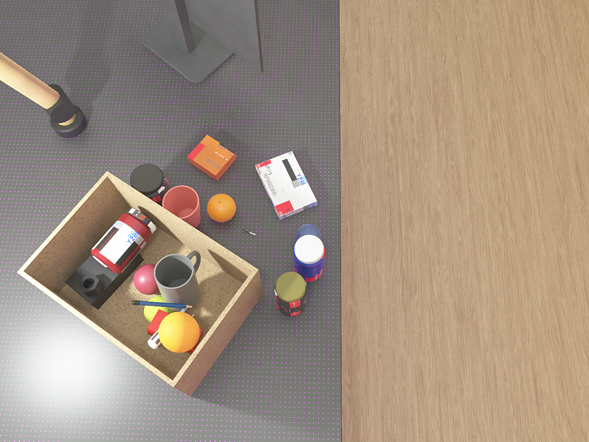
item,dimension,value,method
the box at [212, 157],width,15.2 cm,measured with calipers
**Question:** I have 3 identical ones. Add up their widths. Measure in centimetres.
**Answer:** 45.6 cm

